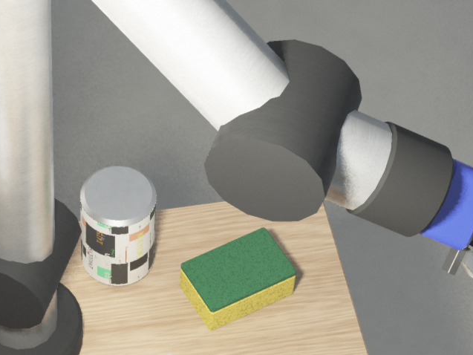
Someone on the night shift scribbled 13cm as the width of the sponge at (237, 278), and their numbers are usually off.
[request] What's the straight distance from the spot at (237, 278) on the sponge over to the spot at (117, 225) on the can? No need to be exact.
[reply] 14cm
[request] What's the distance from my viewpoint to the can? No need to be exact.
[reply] 175cm
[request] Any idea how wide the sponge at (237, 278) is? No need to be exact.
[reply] 7cm
